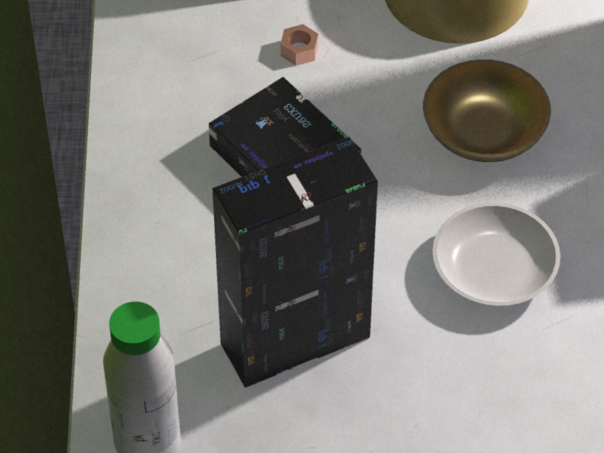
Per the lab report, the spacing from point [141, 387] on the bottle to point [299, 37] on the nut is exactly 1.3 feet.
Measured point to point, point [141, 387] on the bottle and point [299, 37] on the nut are 1.3 feet apart.
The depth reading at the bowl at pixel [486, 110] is 5.1 feet.
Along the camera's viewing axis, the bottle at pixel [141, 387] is 4.3 feet out.
